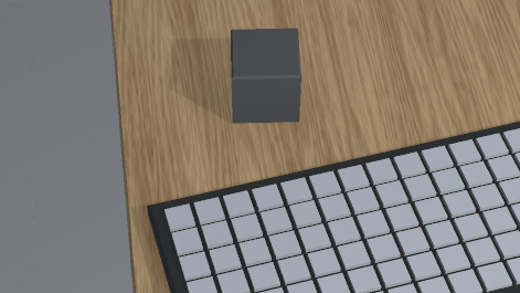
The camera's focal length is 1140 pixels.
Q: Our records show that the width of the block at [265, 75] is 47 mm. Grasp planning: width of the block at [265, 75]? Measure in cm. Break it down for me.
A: True size = 4.7 cm (given)
So the width is 4.7 cm.
